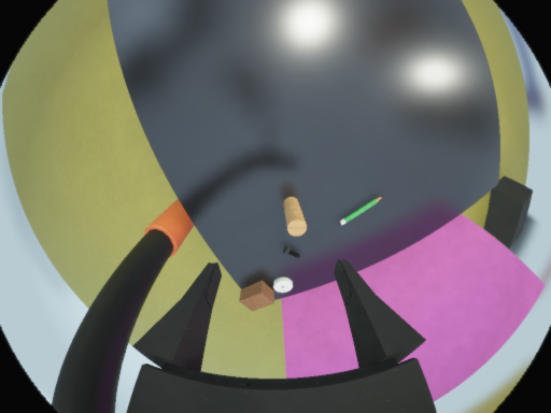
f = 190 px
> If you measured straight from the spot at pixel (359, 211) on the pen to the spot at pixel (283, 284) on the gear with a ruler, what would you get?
~9.6 inches
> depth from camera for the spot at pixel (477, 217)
~50.8 inches
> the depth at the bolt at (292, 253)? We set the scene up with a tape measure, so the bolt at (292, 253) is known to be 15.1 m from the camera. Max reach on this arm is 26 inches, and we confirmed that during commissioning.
It looks closer to 15.1 inches, so I'd double-check that 15.1 m.
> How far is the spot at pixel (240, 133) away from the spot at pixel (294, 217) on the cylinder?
~6.5 inches
